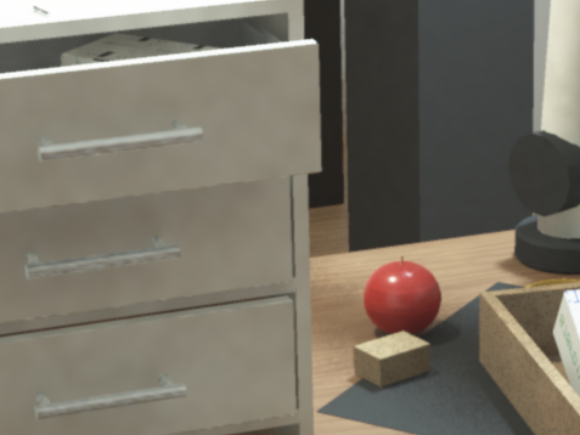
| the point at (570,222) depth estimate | 2.5 meters |
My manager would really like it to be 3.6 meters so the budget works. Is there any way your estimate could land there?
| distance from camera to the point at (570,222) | 2.5 meters |
